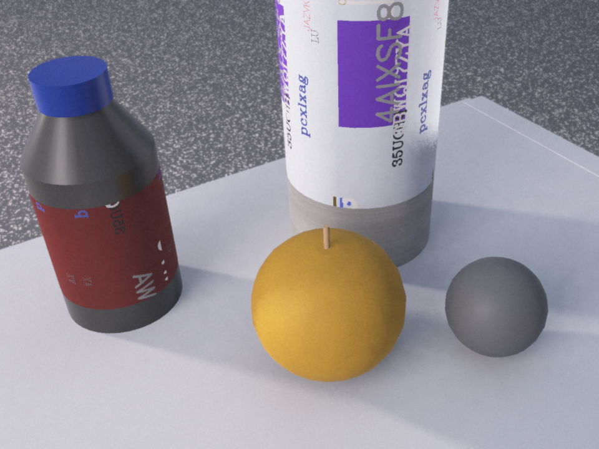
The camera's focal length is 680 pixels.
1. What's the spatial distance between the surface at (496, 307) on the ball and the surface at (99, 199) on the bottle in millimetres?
165
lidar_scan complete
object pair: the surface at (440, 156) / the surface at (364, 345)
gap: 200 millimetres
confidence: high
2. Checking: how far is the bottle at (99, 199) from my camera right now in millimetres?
266
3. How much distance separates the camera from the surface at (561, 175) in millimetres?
393
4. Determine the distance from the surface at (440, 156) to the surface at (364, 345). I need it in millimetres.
200
